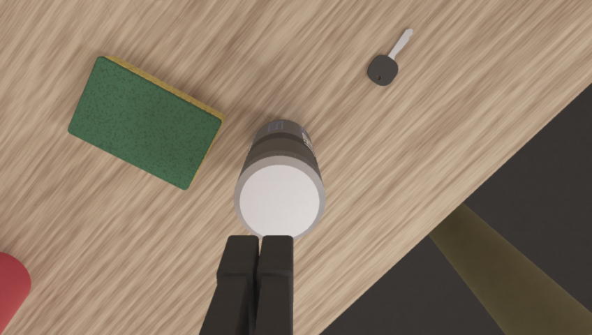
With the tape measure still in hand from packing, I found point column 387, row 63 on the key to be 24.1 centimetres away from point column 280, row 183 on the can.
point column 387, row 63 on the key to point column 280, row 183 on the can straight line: 24.1 centimetres
